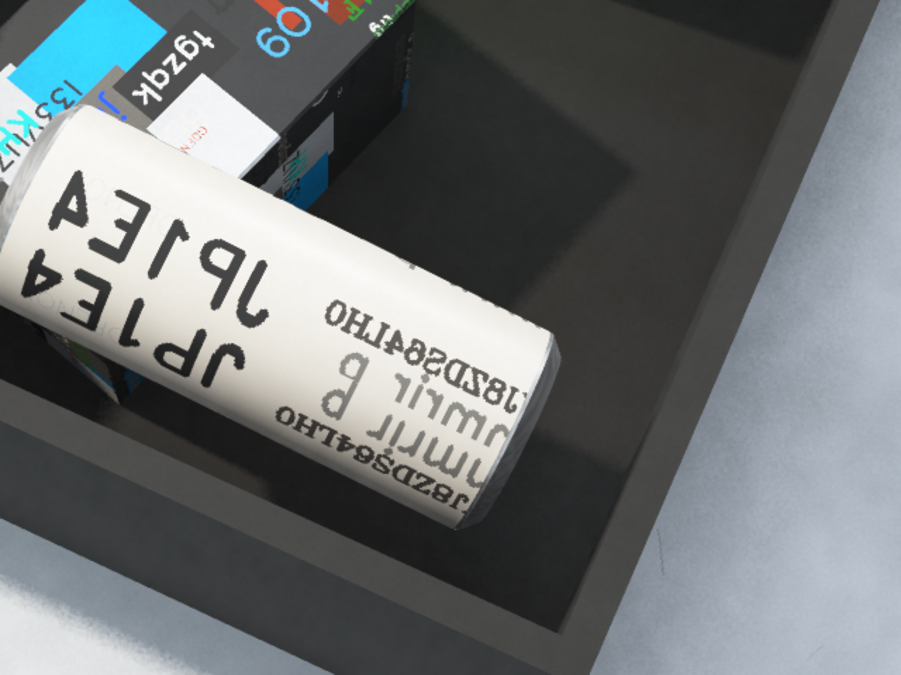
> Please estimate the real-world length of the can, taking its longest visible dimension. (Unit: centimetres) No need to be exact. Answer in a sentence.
My estimate is 13 centimeters.
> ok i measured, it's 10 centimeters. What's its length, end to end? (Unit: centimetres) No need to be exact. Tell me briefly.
10 centimeters.
